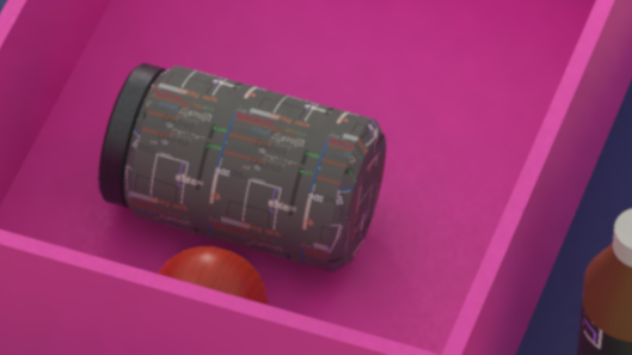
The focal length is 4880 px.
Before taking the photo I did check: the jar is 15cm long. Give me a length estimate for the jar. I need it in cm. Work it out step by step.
Actual size = 15.0 cm (from the question)
So the length is 15.0 cm.
